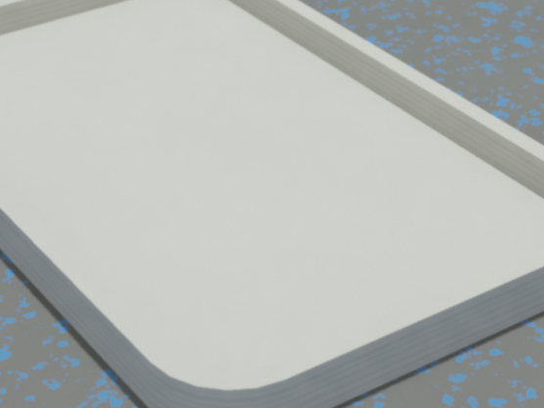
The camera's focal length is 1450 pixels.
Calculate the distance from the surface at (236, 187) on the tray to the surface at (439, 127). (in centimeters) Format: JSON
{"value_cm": 5}
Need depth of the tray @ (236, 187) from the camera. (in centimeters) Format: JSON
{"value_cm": 32}
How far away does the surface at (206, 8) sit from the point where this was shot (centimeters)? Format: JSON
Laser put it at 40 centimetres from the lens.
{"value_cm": 40}
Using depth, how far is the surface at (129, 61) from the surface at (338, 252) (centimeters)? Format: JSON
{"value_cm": 10}
